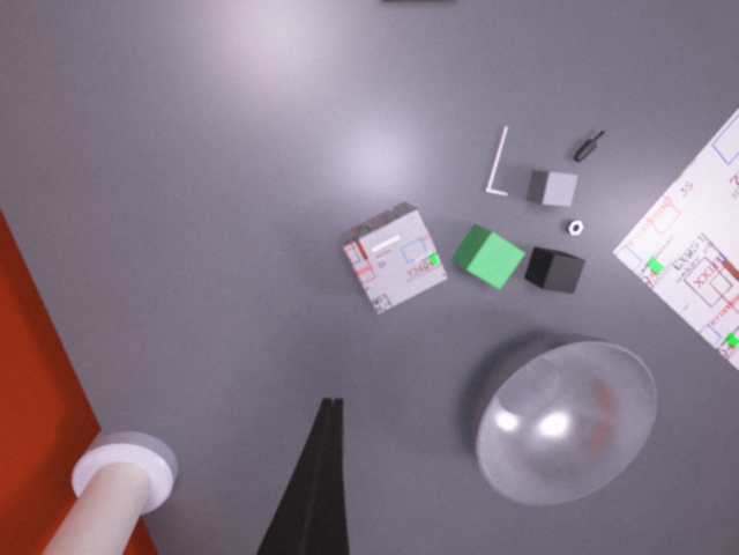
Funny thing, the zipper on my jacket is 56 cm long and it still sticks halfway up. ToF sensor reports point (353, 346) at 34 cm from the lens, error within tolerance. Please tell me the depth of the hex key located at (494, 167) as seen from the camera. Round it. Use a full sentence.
The camera sees the hex key located at (494, 167) at a depth of 31 cm.
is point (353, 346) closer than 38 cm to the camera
yep
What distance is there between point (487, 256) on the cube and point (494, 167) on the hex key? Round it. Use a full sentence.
Point (487, 256) on the cube and point (494, 167) on the hex key are 7 cm apart.
